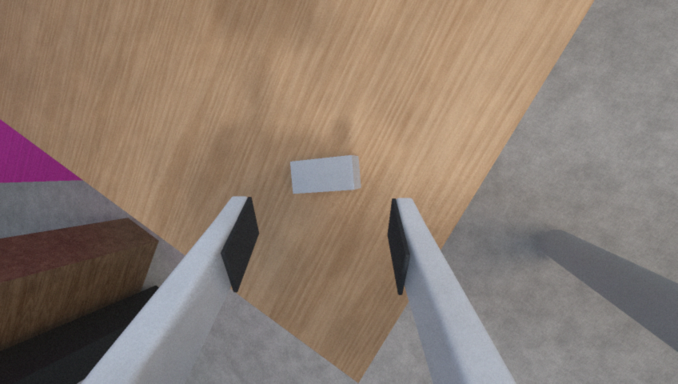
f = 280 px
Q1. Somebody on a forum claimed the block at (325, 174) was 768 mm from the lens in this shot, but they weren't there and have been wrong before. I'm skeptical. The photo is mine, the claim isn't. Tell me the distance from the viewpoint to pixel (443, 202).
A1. About 306 mm

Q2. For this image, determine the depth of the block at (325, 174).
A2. About 312 mm

